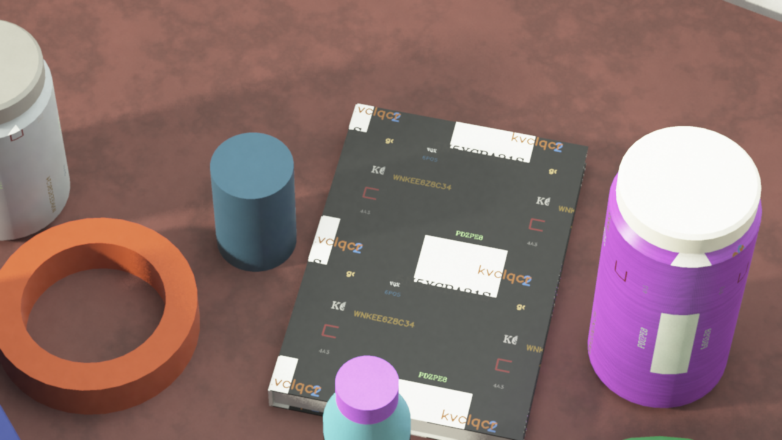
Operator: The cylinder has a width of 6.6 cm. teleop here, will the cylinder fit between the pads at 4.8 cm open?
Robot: Nope.
